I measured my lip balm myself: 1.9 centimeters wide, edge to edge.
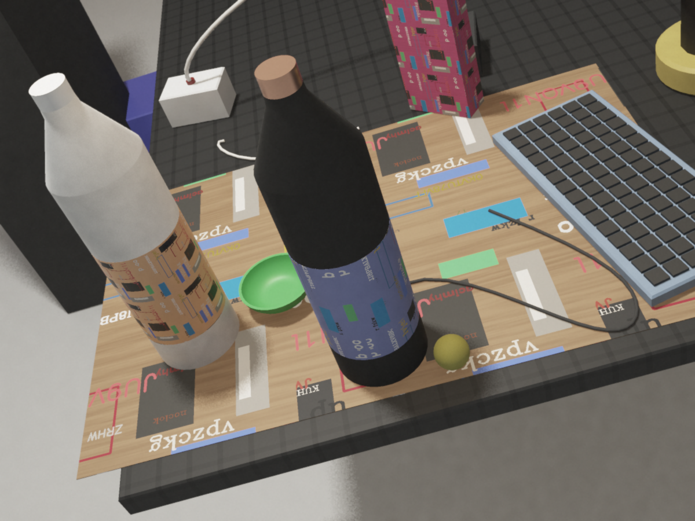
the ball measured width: 3.1 centimeters
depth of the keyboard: 81.8 centimeters
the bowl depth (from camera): 87.3 centimeters
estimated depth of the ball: 71.4 centimeters
